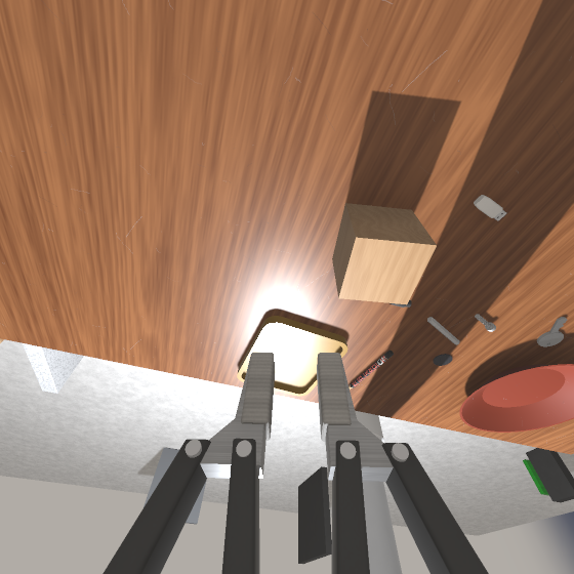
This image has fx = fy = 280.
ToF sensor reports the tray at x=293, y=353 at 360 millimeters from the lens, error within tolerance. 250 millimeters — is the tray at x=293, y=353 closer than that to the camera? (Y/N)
N
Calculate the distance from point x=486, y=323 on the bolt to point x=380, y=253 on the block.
198 millimeters
